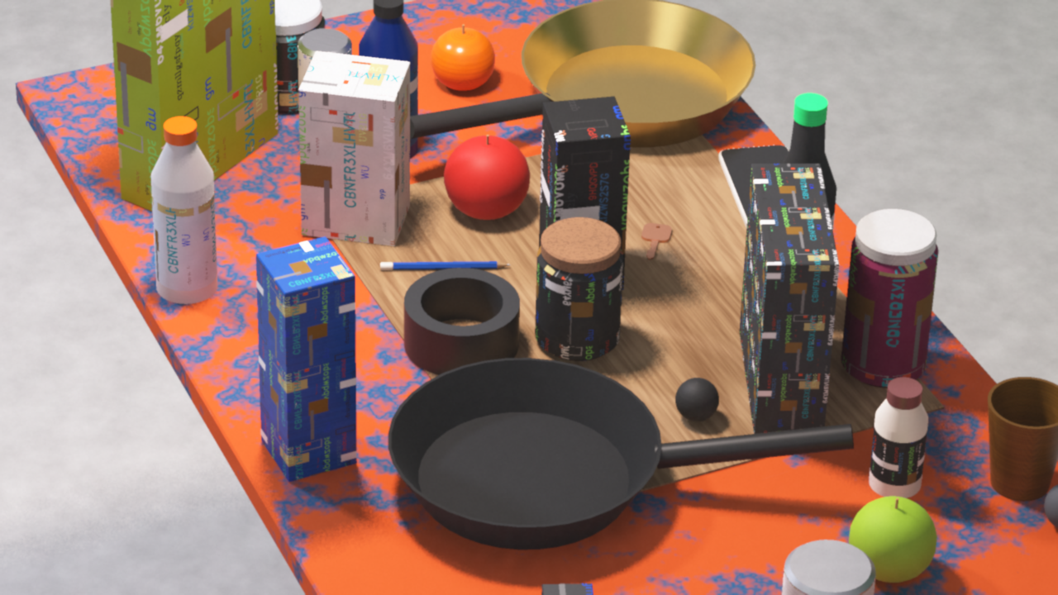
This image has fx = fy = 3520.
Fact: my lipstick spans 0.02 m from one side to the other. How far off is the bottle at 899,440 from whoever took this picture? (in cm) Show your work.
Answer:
Physical size ≈ 4.5 cm
Endpoints: (874, 434), (926, 440)
Size in pixels = √((926 − 874)² + (440 − 434)²) = 52 px
Depth = focal length × physical size ÷ size in pixels = 3520 × 4.5 ÷ 52 = 304.6 cm
